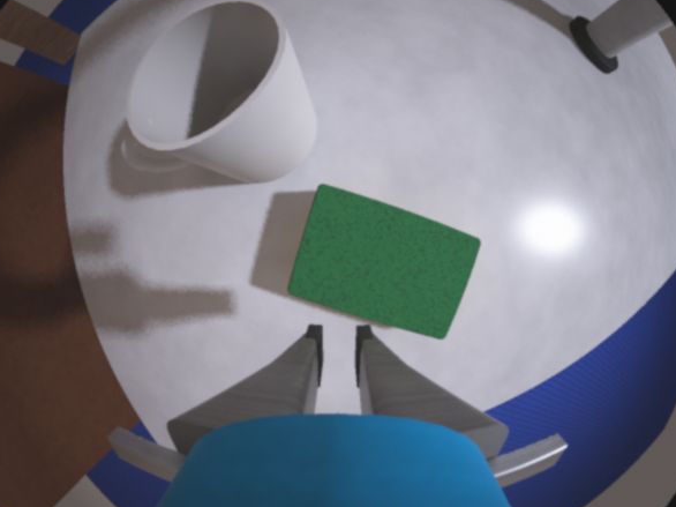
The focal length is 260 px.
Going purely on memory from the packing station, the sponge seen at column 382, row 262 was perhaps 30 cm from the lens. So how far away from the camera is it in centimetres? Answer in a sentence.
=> The scene depth at the sponge seen at column 382, row 262 is 15.9 cm.
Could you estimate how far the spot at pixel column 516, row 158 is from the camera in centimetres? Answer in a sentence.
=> The distance between the lens and the spot at pixel column 516, row 158 is 17.6 cm.
